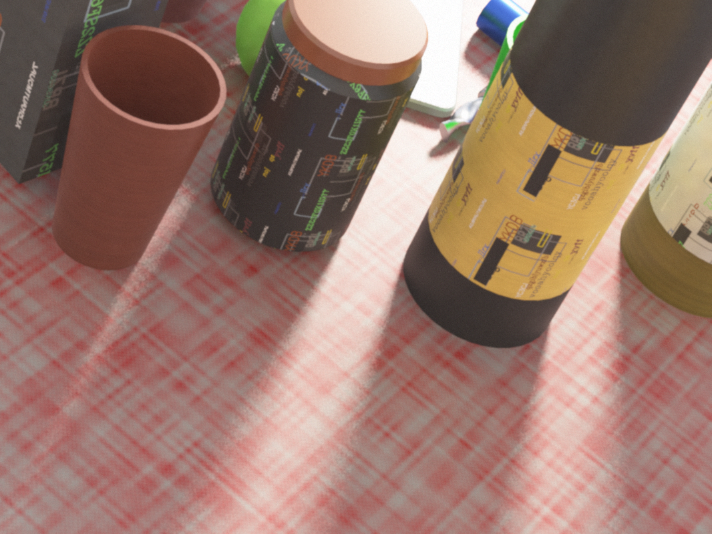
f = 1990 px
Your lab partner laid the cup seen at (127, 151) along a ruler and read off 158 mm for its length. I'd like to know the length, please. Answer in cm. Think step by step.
Real span = 15.8 cm (as stated)
So the length is 15.8 cm.
